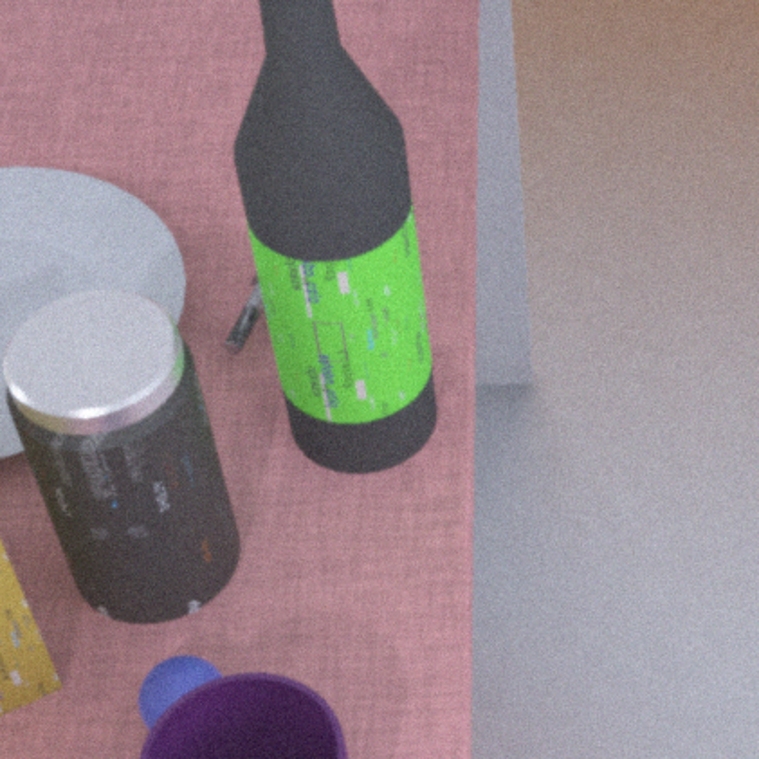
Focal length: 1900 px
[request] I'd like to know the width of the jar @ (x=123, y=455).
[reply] approximately 7.7 centimeters
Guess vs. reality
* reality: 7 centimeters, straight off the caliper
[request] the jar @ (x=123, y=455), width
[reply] 7 centimeters
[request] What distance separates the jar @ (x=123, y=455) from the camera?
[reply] approximately 73.3 centimeters
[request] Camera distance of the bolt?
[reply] approximately 92.4 centimeters
